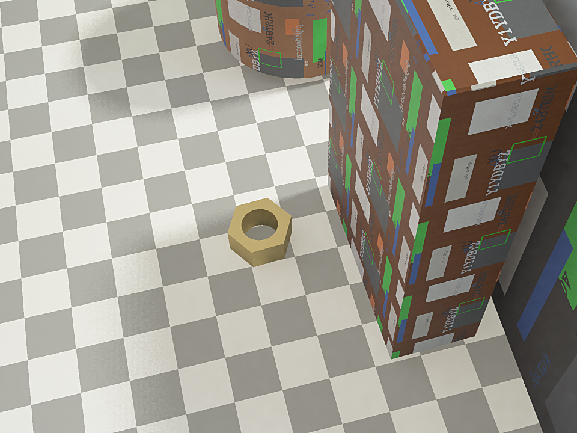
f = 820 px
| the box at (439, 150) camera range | 221 mm |
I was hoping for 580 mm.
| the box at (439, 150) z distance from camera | 221 mm |
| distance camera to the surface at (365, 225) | 329 mm |
